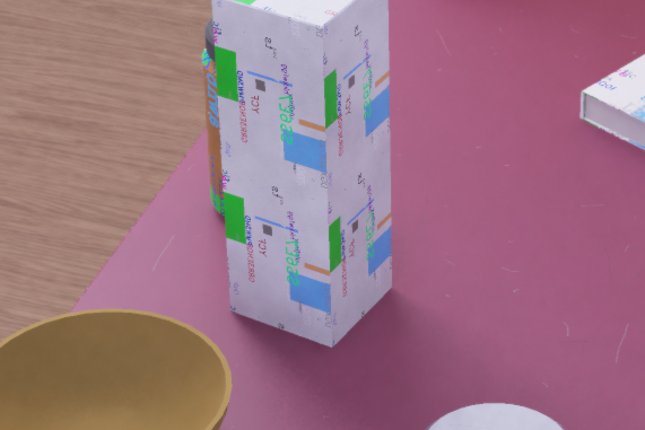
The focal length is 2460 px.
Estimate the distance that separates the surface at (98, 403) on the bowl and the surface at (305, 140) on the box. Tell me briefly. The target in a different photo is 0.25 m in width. About 0.18 m, straight-line.
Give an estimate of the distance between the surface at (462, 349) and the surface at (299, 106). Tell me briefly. 0.18 m or so.
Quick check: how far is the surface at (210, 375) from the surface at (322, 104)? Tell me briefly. Somewhere around 0.16 m.
